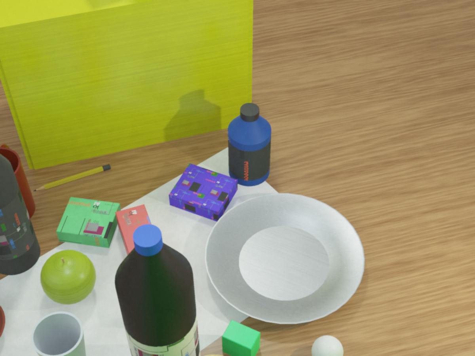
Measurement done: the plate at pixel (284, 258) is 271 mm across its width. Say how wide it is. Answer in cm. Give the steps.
Physical size = 27.1 cm (as stated)
There's nothing to calculate: the width is 27.1 cm.
